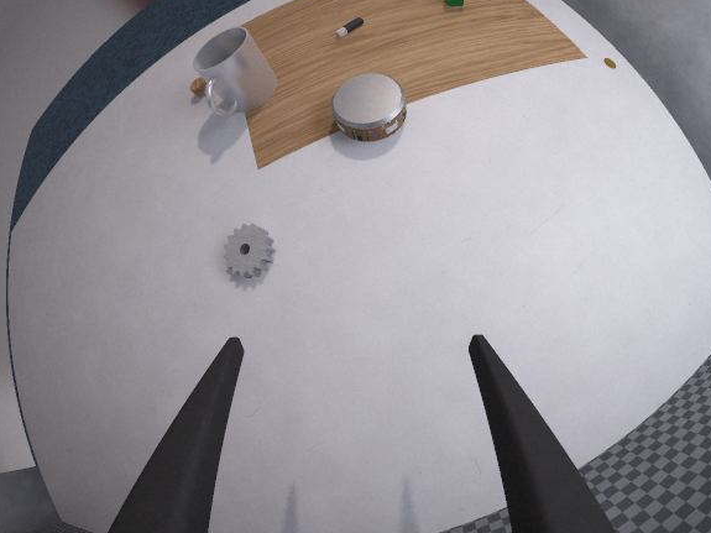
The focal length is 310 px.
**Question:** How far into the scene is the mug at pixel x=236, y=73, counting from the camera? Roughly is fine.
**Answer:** Around 31 centimeters

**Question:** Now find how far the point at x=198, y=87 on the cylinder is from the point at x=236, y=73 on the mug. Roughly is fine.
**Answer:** Around 14 centimeters

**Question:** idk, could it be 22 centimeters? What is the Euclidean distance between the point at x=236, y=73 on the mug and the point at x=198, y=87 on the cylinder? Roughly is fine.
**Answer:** Around 14 centimeters

